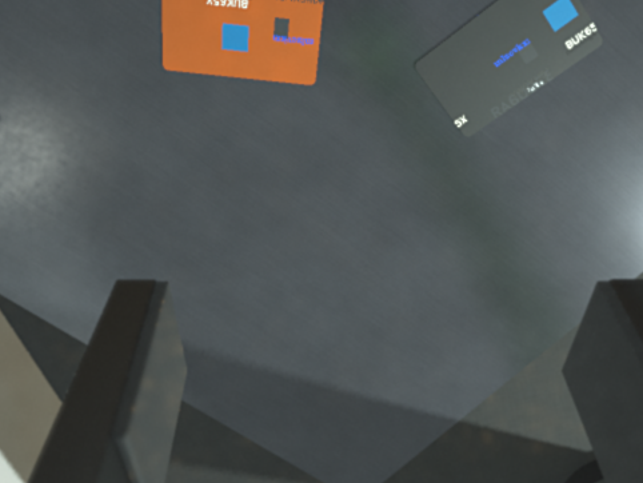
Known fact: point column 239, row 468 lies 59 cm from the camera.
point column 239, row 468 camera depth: 59 cm
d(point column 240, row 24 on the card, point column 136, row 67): 8 cm
